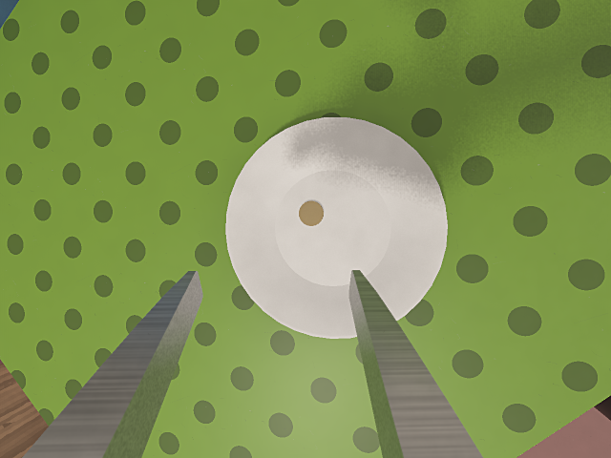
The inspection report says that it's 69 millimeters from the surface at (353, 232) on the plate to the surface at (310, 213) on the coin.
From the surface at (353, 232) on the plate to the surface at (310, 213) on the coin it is 69 millimeters.
